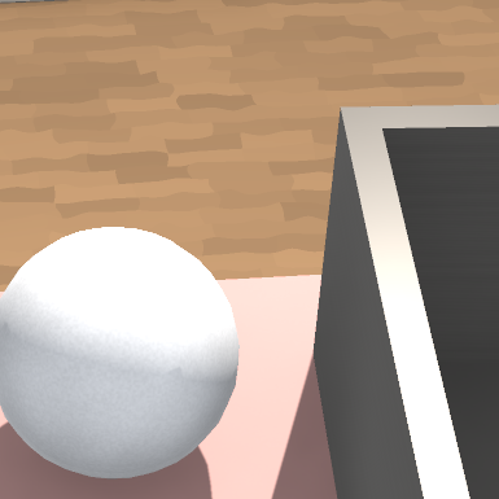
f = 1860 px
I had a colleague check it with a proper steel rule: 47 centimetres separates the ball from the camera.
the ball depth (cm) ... 47
